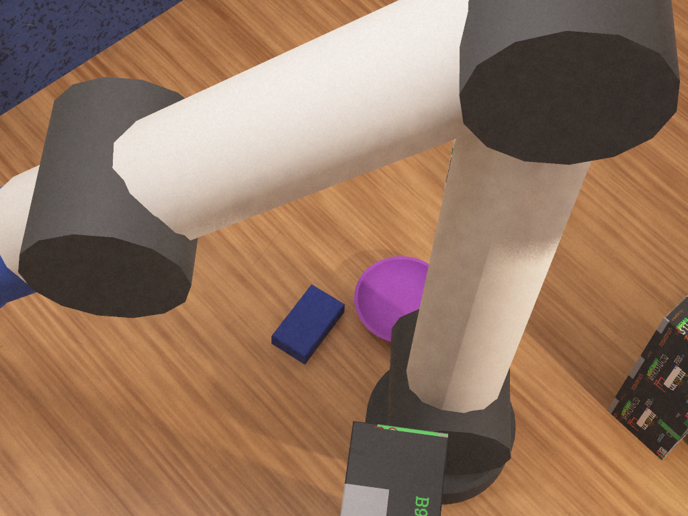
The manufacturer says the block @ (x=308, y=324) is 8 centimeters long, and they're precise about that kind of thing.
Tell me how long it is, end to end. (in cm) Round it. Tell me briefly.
8 centimeters end to end.
